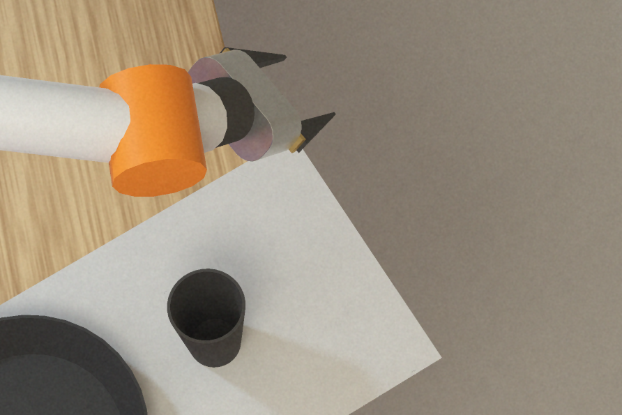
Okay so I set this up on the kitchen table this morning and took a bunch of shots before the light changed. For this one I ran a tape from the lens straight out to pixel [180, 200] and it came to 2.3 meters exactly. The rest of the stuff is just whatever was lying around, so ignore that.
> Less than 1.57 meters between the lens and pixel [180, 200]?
No
